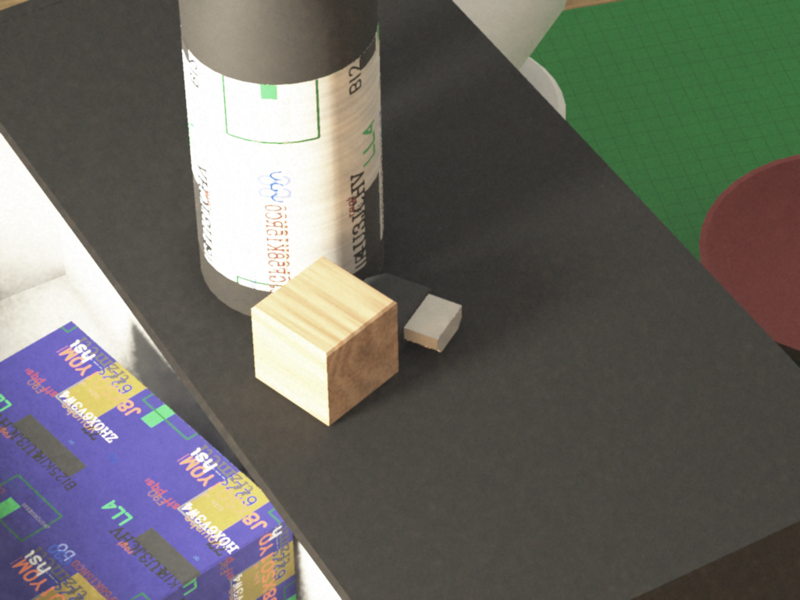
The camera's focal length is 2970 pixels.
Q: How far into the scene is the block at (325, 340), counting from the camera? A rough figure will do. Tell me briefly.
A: In camera coordinates, the block at (325, 340) has a depth of 101 centimetres.
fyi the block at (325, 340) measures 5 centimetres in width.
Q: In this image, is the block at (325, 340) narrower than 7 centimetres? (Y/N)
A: Y.
